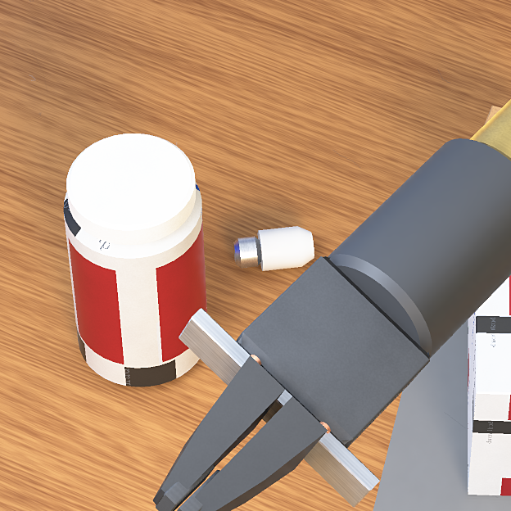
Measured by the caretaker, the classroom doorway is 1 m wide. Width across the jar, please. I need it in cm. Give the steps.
Depth: about 129.1 cm
Endpoints: (69, 263), (203, 256)
Span in the image = sqrt((203 - 69)^2 + (263 - 256)^2) = 134 px
Focal length: about 2580 px
Actual span = depth * span in the image / focal length = 129.1 * 134 / 2580 = 6.7 cm
